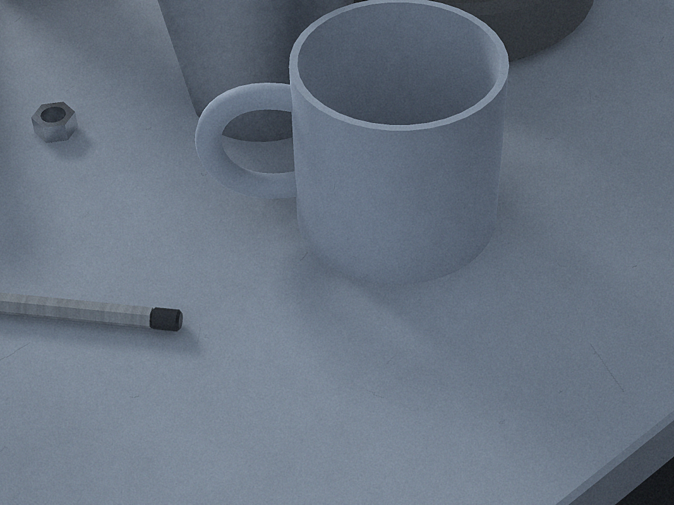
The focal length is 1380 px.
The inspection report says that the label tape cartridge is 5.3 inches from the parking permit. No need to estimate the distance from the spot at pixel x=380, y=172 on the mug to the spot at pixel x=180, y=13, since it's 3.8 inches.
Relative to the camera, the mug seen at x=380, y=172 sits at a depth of 16.3 inches.
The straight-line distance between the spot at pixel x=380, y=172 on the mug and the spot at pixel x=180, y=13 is 3.8 inches.
